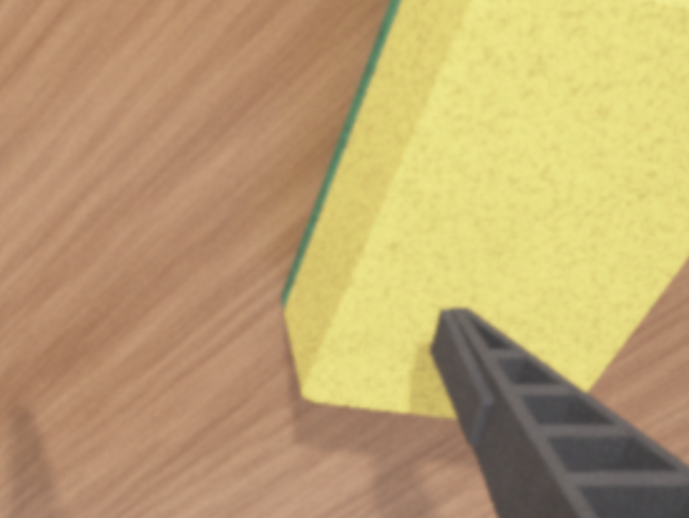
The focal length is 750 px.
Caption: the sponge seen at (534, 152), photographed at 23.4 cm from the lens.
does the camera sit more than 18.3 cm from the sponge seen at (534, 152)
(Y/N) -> Y
